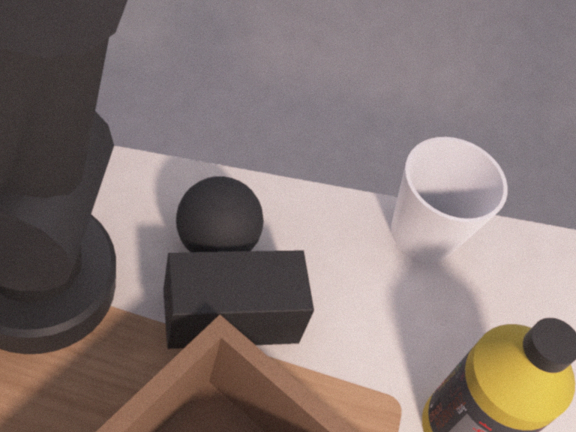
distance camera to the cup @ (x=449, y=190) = 70.4 cm.
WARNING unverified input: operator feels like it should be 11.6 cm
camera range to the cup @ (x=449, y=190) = 70.4 cm.
